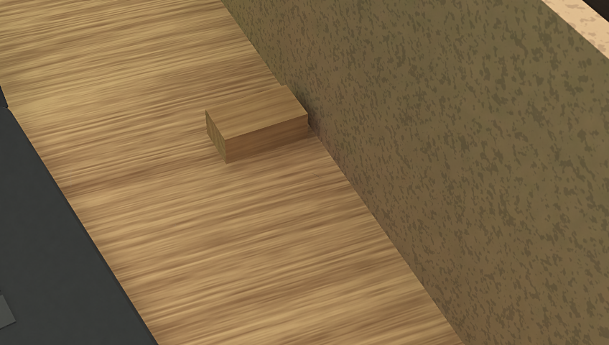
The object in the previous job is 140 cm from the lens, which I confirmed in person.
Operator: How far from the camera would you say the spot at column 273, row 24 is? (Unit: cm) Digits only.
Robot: 48.4
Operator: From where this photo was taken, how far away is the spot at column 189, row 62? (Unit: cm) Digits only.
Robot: 51.5
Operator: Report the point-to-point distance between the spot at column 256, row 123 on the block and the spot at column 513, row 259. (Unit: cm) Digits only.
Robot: 17.3
